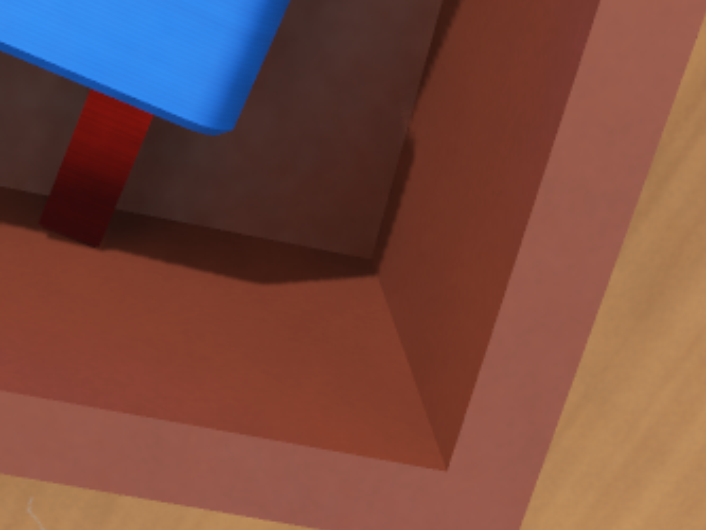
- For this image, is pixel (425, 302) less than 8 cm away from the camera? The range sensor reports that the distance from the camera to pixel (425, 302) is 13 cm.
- No
